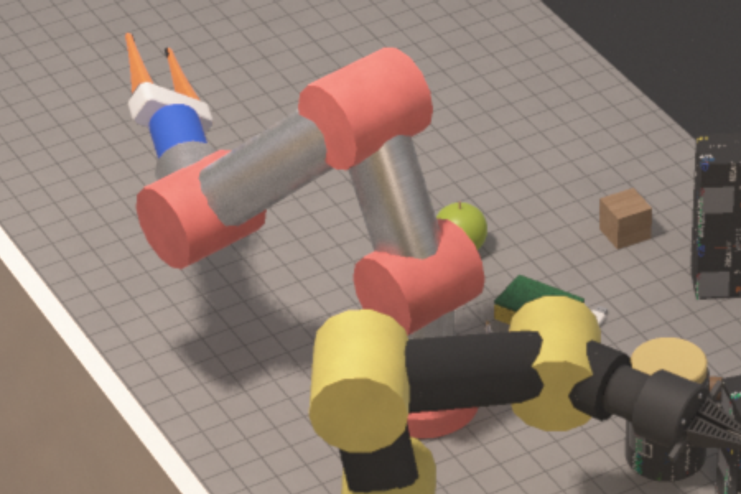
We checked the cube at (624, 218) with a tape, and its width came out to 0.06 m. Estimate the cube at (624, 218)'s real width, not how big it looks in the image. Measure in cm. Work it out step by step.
Real size ~ 6.0 cm (given)
So the width is 6.0 cm.
